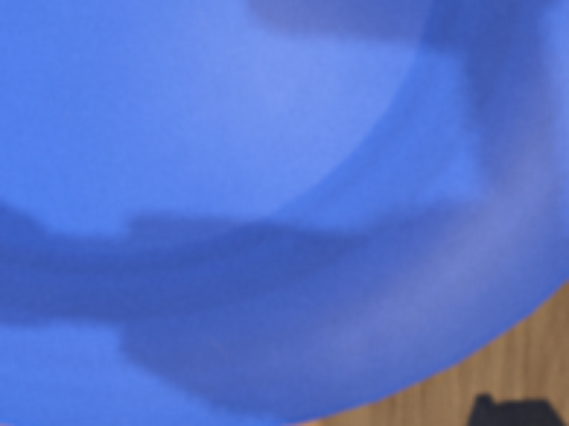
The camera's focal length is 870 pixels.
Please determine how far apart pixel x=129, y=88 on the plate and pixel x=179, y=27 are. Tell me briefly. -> ~1.6 centimetres
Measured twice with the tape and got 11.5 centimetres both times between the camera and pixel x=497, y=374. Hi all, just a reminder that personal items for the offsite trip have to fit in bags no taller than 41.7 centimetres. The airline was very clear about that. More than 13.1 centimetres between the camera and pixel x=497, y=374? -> no
